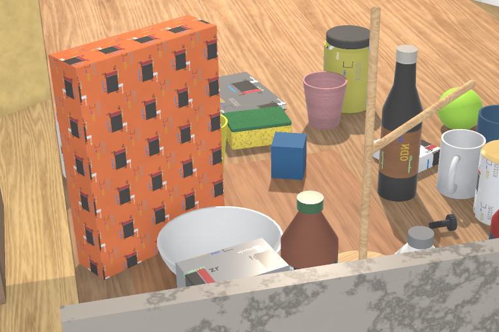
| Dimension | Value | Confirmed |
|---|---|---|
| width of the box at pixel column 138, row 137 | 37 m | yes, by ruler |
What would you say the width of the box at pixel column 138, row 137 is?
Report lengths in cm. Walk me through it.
37 m can't be right, so I'll go by the picture.
Depth ~ 118.0 cm
Endpoints: (63, 159), (221, 136)
Span in pixels = sqrt((221 - 63)**2 + (159 - 136)**2) = 160 px
Focal length ~ 920 px
Real span = depth * span in pixels / focal length = 118.0 * 160 / 920 = 20.5 cm
